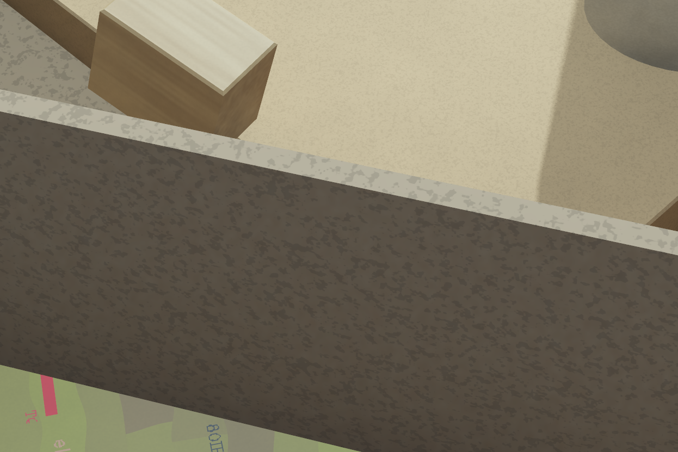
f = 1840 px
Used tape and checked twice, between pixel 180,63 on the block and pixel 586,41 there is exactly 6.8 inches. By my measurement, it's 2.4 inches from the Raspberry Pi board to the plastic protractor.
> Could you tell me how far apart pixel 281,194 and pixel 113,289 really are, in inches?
3.6 inches
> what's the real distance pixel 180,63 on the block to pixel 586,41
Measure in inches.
6.8 inches
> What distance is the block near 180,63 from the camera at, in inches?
24.9 inches
